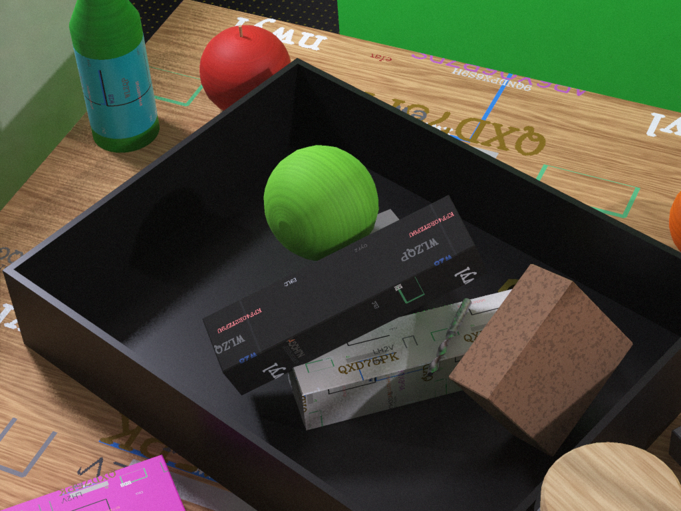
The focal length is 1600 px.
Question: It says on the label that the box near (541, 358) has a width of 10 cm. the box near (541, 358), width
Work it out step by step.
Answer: Actual size ≈ 10.0 cm, as given
There's nothing to calculate: the width is 10.0 cm.
